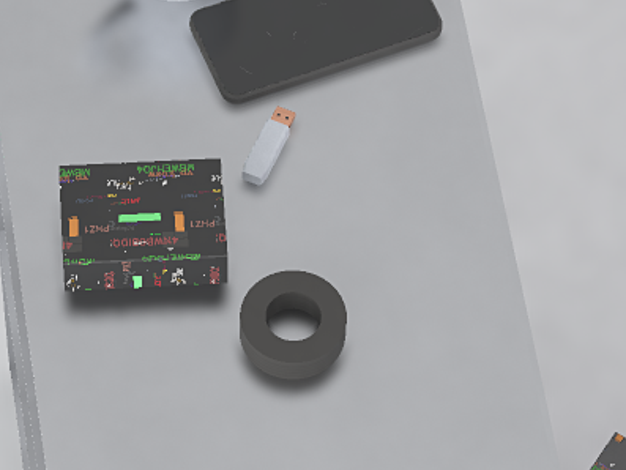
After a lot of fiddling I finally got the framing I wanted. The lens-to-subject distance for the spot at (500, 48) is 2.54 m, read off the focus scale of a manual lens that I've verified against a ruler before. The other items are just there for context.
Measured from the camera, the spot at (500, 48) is 2.54 m away.
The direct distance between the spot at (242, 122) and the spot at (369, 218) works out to 0.09 m.
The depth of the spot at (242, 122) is 1.88 m.
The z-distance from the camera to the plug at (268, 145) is 1.86 m.
